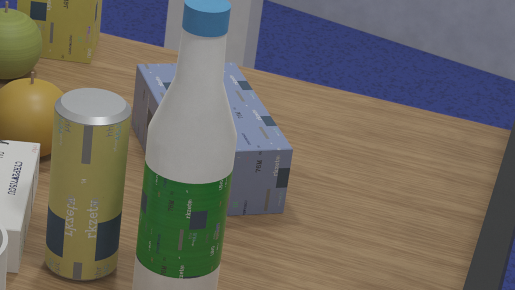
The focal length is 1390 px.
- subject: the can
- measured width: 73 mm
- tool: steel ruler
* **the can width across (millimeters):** 73
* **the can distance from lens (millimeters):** 1342
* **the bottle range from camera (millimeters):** 1269
